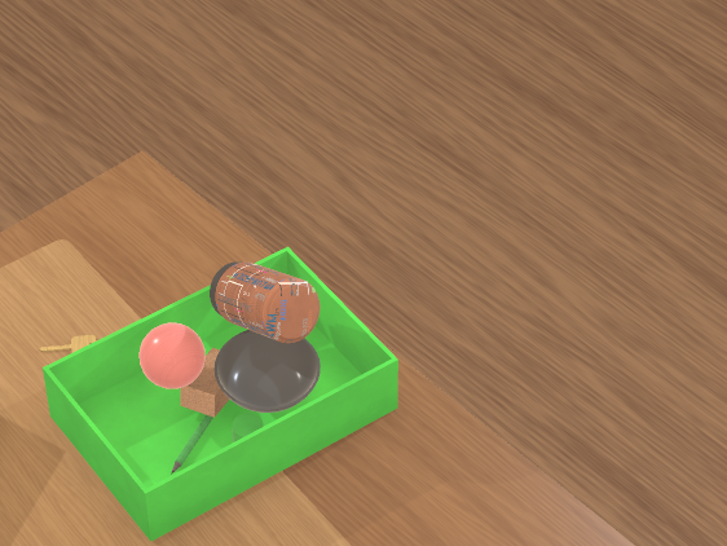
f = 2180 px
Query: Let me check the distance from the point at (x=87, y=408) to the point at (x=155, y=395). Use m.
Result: 0.07
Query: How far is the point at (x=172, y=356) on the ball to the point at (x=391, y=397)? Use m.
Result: 0.23
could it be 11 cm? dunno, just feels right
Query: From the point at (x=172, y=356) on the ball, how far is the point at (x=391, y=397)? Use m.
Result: 0.23
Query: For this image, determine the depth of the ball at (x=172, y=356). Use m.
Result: 2.18
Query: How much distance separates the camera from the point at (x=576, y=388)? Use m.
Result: 3.16
